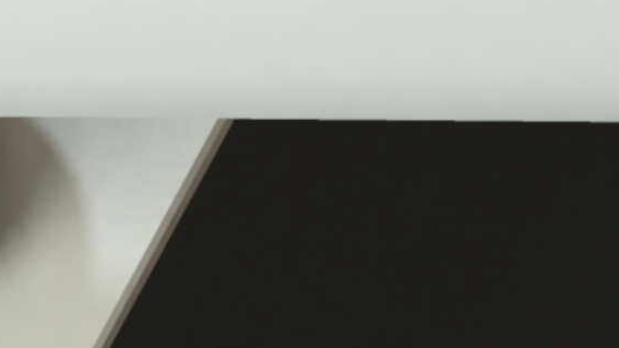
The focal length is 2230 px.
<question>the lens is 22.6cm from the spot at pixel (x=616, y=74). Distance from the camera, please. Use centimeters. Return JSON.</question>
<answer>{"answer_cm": 22.6}</answer>
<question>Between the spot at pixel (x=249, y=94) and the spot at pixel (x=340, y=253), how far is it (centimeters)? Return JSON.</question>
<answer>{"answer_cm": 120.4}</answer>
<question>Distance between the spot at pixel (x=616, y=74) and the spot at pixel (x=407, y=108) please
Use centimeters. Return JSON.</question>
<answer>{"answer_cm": 2.2}</answer>
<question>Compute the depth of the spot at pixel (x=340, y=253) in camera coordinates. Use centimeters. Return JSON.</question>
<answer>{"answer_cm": 142.5}</answer>
